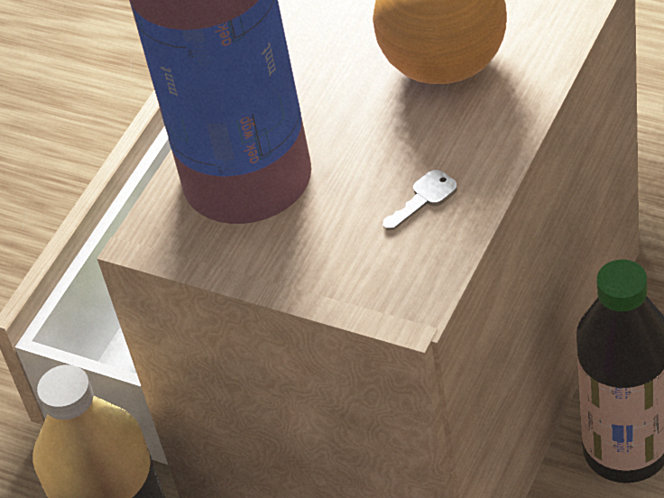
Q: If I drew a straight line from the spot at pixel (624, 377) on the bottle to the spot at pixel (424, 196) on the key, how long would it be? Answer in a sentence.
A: The straight-line distance between the spot at pixel (624, 377) on the bottle and the spot at pixel (424, 196) on the key is 195 mm.
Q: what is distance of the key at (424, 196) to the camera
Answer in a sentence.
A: The z-distance from the camera to the key at (424, 196) is 1099 mm.
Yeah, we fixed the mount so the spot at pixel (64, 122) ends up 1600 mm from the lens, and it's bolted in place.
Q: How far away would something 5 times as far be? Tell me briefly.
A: It works out to 8000 mm.
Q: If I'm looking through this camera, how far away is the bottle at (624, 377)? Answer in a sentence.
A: The camera is separated from the bottle at (624, 377) by 1215 mm.
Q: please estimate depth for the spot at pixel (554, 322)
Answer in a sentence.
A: In camera coordinates, the spot at pixel (554, 322) has a depth of 1261 mm.
